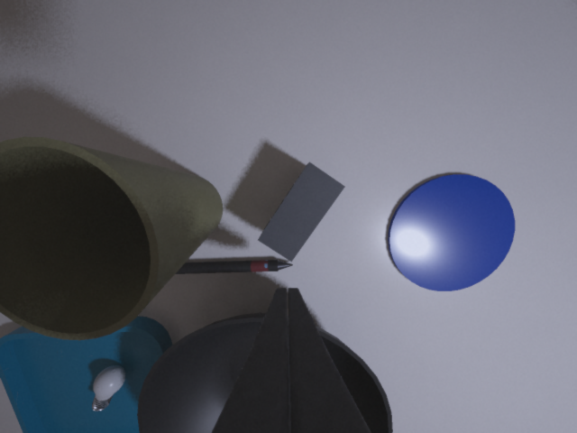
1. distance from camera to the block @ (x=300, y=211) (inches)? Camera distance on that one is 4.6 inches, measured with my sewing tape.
4.6 inches
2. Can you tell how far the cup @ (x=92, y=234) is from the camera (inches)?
4.2 inches
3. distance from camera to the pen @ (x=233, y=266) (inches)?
6 inches
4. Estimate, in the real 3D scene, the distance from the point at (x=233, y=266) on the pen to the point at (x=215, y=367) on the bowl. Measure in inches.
3.5 inches
